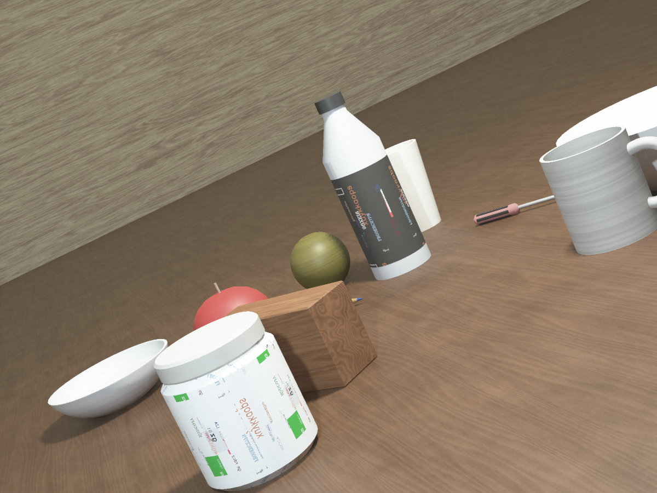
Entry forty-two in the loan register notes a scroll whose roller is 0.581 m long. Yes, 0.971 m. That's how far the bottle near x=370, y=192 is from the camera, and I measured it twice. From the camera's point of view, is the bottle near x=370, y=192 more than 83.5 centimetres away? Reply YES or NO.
YES

